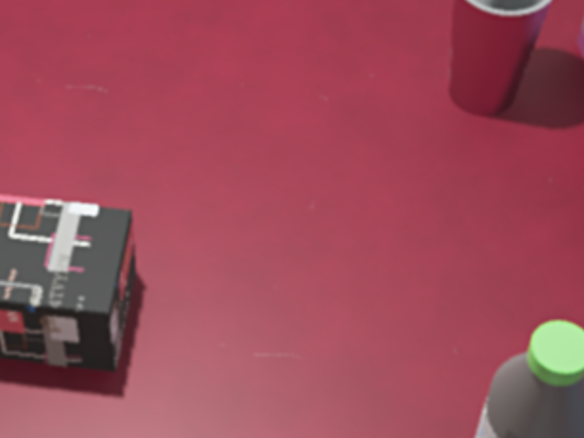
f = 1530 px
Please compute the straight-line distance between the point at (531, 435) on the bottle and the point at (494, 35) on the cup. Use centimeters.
31.3 centimeters
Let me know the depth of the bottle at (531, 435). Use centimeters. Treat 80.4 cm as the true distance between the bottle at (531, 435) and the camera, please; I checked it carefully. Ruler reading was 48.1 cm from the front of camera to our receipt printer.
80.4 centimeters
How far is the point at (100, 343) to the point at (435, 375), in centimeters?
21 centimeters
